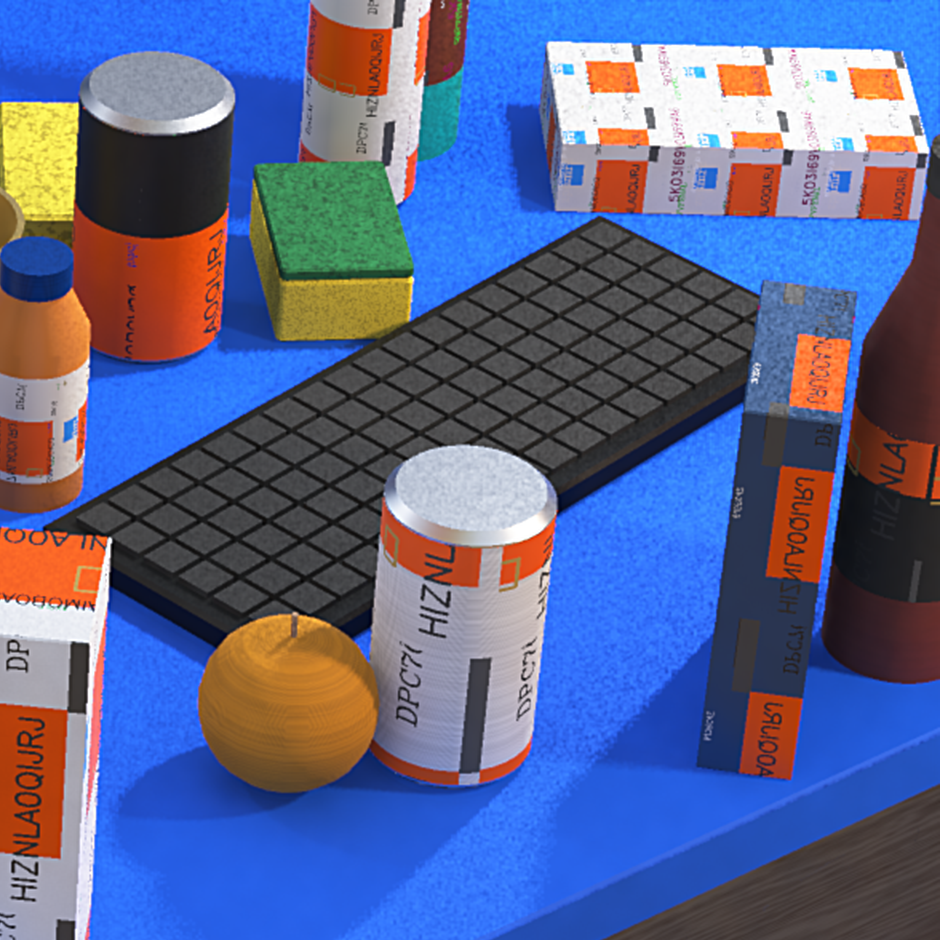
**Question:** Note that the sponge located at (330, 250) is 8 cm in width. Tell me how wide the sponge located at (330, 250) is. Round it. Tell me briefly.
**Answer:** Based on your figure, 8 cm.

